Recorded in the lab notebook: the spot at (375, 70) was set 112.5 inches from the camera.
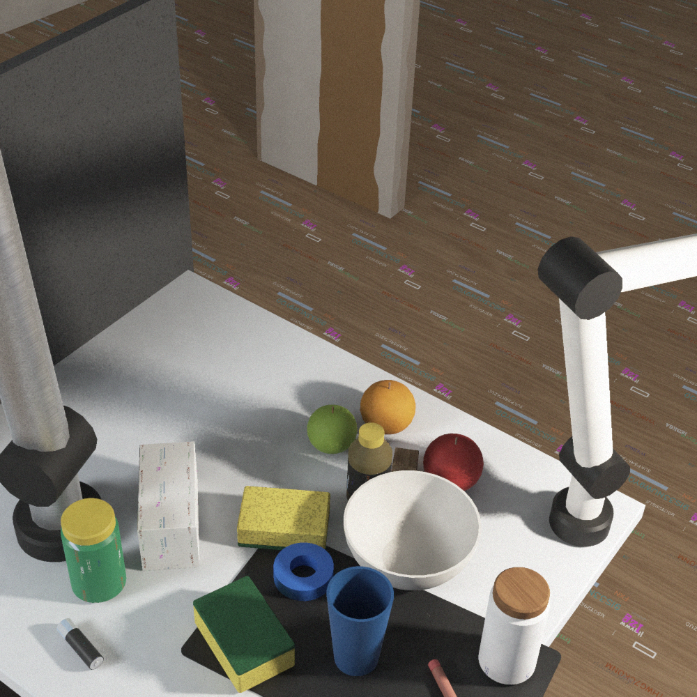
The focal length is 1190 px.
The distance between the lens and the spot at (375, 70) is 112.5 inches.
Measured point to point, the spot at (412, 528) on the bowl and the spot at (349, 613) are 6.8 inches apart.
